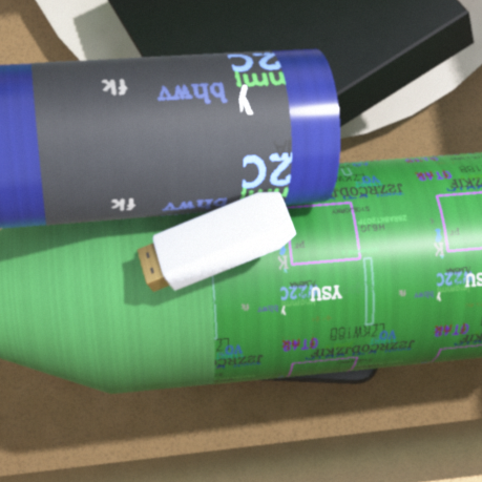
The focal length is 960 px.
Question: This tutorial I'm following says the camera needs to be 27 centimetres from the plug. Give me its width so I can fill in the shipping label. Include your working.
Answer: Depth ≈ 28.9 cm
Edges: (204, 215), (225, 269)
Size in the image = sqrt((225 - 204)^2 + (269 - 215)^2) = 58 px
True size = depth * size in the image / focal length = 28.9 * 58 / 960 = 1.7 cm
